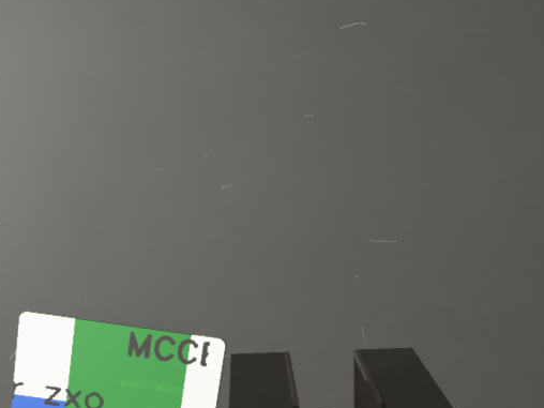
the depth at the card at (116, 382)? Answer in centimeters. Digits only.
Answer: 31
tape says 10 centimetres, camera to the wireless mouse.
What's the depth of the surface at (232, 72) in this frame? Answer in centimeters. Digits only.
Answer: 29
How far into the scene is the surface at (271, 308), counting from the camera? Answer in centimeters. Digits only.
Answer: 31
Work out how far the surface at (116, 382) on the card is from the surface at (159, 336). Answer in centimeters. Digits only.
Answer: 3
